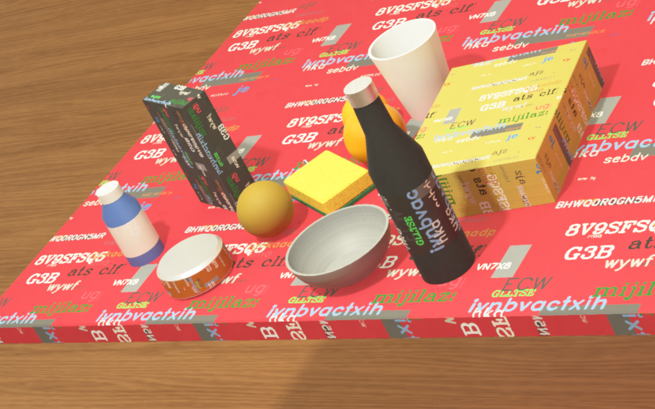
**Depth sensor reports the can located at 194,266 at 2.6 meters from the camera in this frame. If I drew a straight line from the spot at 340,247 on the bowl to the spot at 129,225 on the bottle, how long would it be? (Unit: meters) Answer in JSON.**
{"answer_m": 0.39}

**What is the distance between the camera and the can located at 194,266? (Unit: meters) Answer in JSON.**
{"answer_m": 2.6}

